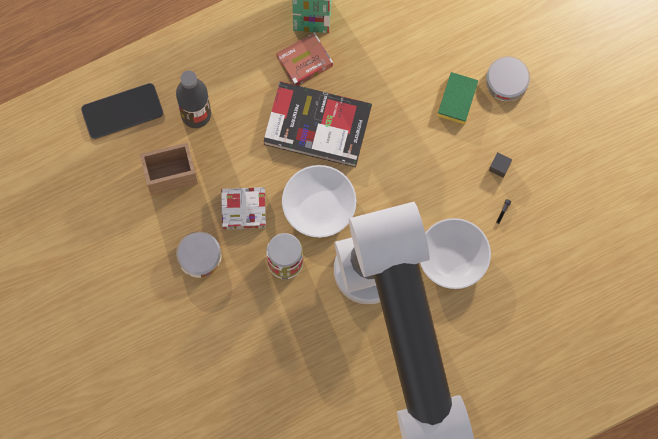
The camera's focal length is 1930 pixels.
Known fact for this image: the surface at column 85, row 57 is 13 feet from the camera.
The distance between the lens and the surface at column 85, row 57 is 13 feet.
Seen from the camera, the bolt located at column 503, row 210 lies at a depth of 10.2 feet.
